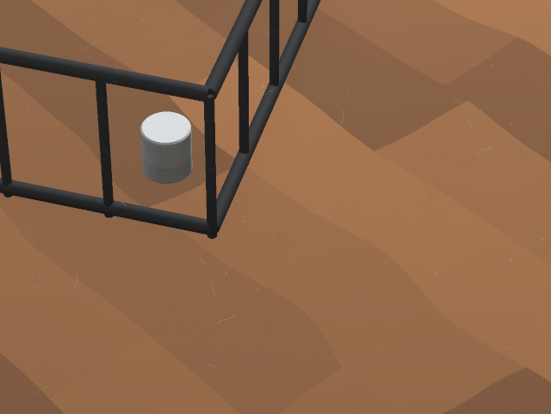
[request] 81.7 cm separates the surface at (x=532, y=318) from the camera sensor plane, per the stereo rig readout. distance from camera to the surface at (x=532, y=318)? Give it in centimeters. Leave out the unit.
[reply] 81.7
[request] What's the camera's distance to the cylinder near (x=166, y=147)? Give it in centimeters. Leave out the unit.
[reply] 85.6
